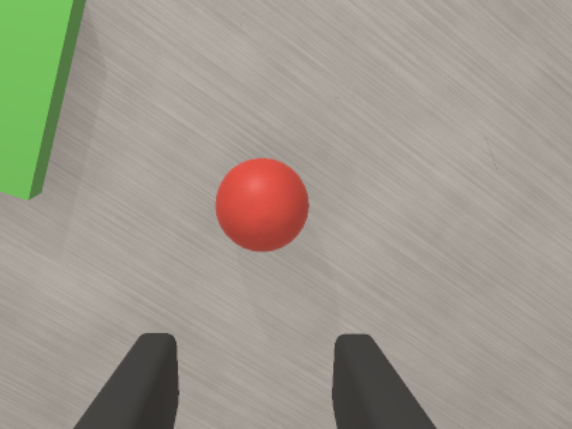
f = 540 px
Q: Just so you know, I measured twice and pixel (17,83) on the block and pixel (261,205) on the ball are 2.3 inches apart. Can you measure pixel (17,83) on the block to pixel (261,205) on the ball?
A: 2.3 inches
